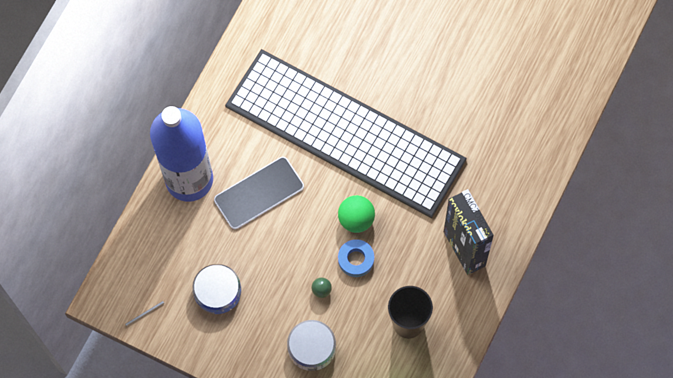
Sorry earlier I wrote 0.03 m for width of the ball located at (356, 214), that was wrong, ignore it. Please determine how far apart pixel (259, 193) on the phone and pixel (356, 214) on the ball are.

0.19 m.

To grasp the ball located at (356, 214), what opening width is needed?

0.06 m.

